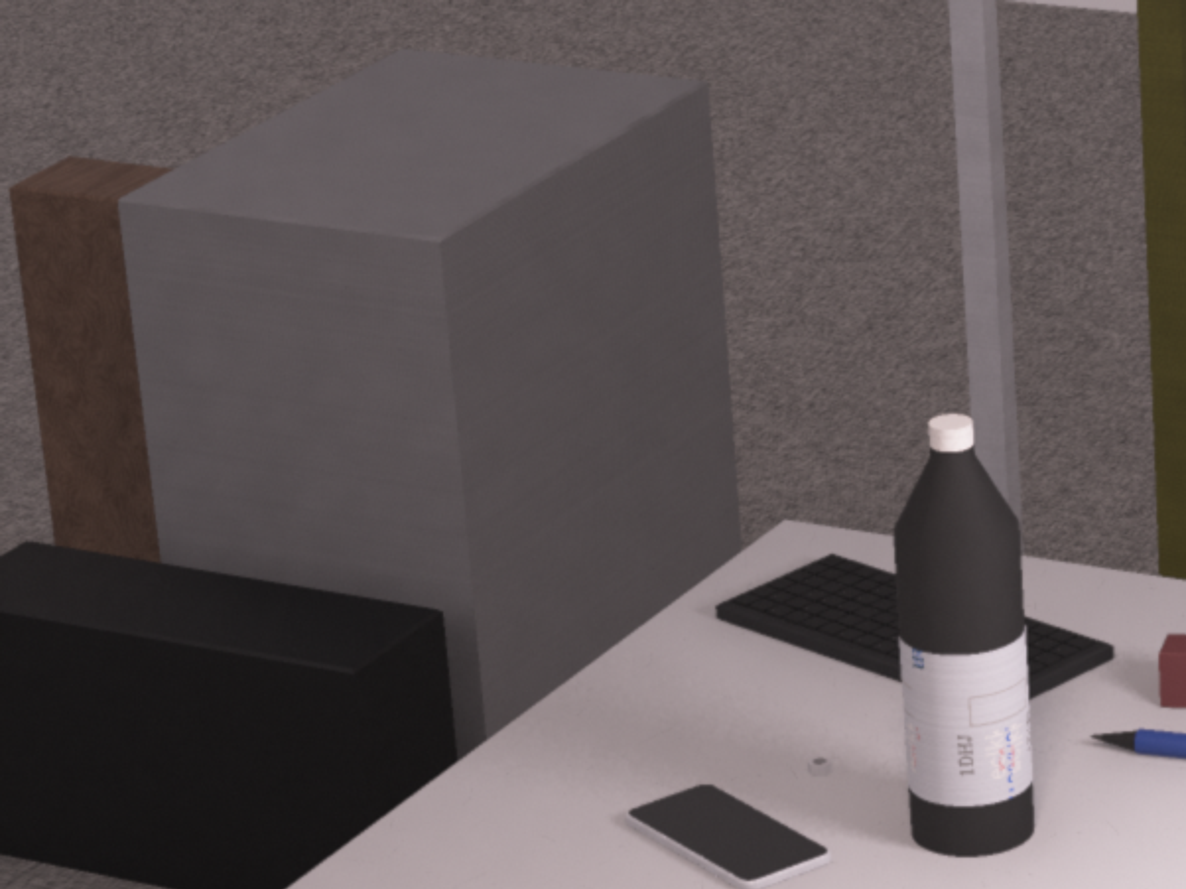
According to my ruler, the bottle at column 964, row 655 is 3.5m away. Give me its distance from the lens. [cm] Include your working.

Distance = 350.0 cm, as given
No estimate is needed, so the answer is 350.0 cm.
